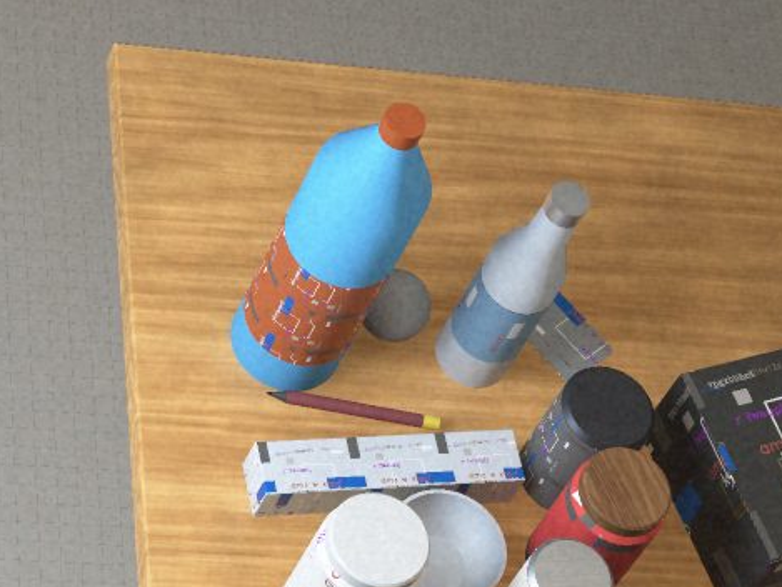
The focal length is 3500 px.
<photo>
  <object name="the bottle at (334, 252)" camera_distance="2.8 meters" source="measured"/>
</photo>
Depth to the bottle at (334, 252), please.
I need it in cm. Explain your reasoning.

Depth = 280.0 cm (given)
There's nothing to calculate: the depth is 280.0 cm.
